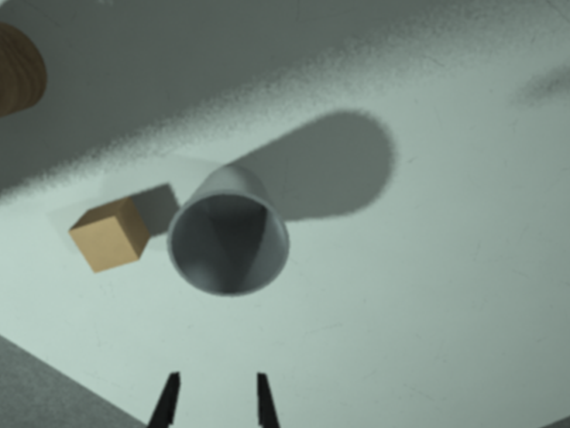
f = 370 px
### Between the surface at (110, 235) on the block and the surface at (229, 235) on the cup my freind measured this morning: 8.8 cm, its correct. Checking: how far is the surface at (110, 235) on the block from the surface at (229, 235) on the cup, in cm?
8.8 cm

